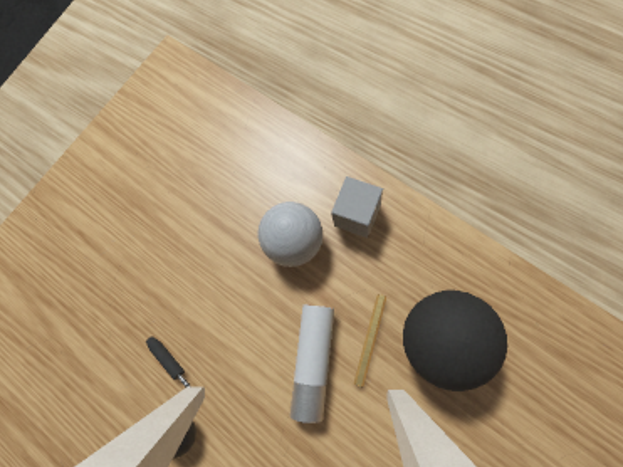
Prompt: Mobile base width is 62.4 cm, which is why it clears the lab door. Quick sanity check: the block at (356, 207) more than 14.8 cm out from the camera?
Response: Yes

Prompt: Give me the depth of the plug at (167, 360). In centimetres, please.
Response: 23.1 cm

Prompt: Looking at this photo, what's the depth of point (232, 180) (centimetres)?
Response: 27.1 cm

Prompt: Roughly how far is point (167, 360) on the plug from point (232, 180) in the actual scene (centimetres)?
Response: 13.7 cm

